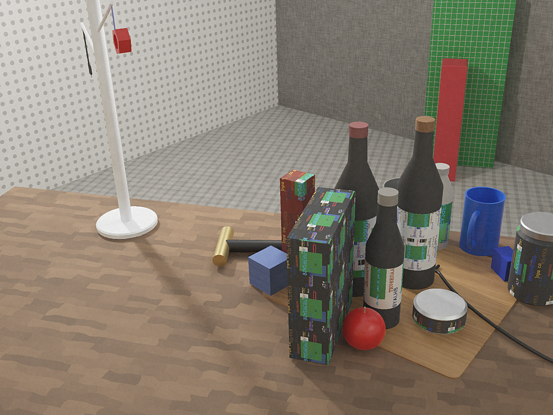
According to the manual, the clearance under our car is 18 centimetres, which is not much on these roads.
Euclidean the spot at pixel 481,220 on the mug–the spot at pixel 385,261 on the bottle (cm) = 30.8
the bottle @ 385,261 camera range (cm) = 96.2
